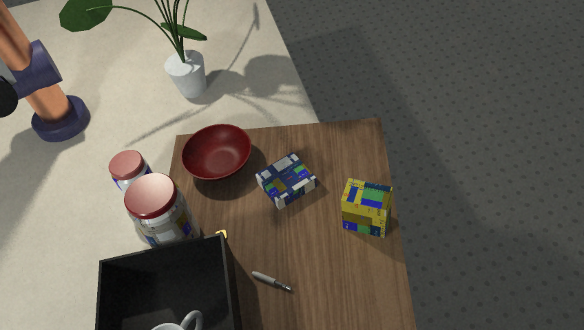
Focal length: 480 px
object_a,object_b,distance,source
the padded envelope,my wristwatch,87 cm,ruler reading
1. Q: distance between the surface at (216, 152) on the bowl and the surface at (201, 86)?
18.9 cm
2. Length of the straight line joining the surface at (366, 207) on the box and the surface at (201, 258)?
28.9 cm
